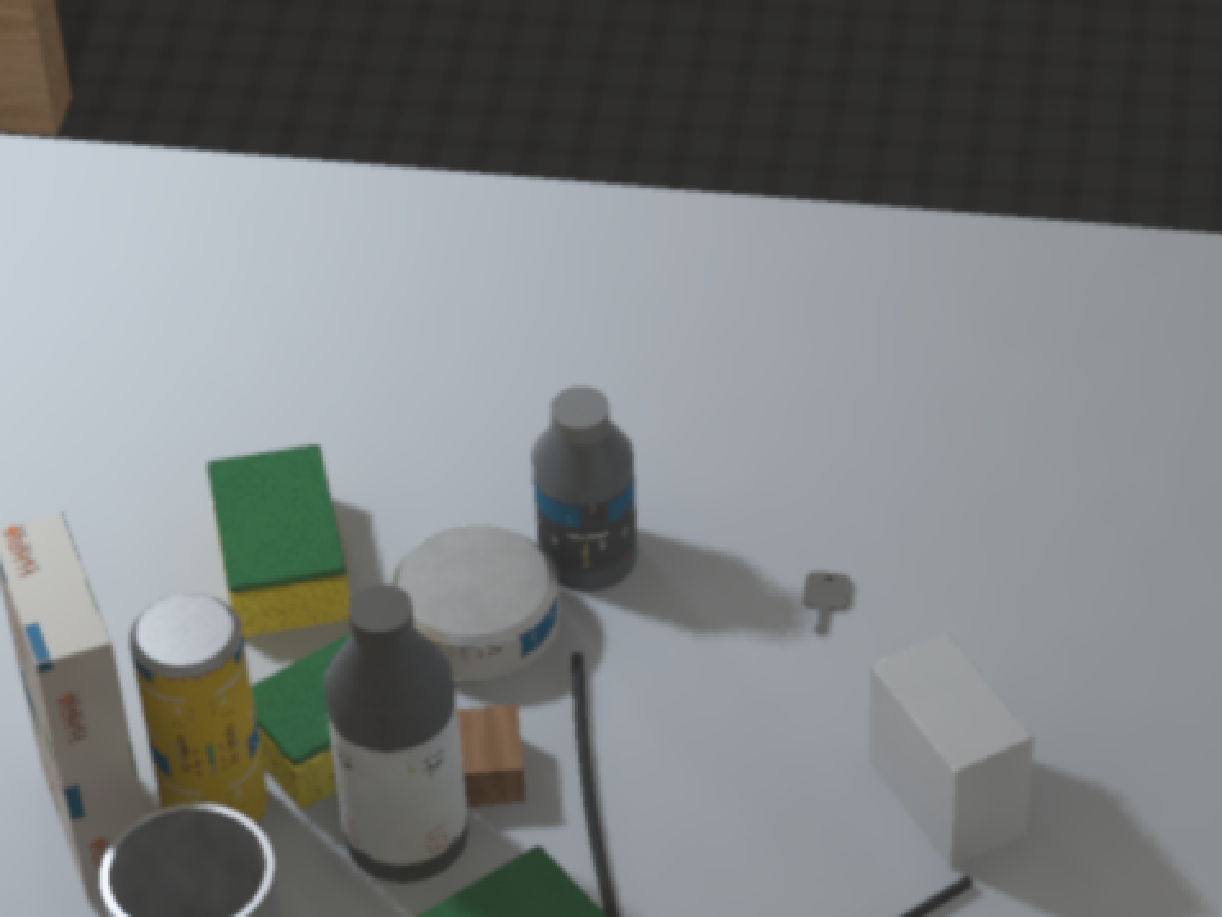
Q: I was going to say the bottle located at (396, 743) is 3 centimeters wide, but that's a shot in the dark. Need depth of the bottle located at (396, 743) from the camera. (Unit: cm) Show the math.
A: Actual span ≈ 6.0 cm
Opposite edges: (331, 741), (458, 725)
Apparent span = sqrt((458 - 331)^2 + (741 - 725)^2) = 128 px
Focal length ≈ 3810 px
Distance = focal length * actual span / apparent span = 3810 * 6.0 / 128 = 178.6 cm
